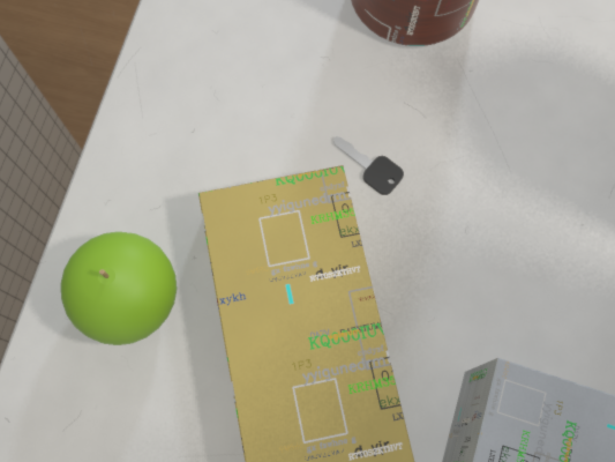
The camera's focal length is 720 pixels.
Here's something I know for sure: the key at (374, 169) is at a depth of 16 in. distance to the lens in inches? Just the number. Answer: 16
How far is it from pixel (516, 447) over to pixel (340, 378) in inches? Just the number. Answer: 3.3
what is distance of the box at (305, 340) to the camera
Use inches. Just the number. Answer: 13.7
